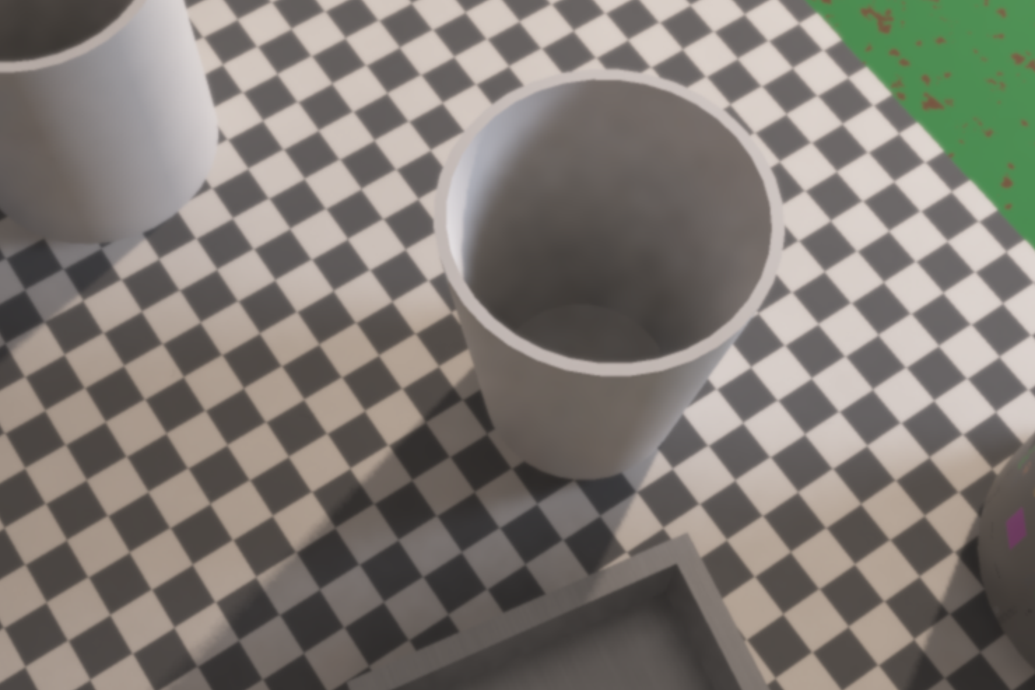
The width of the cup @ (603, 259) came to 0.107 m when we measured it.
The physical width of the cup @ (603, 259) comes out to 0.107 m.
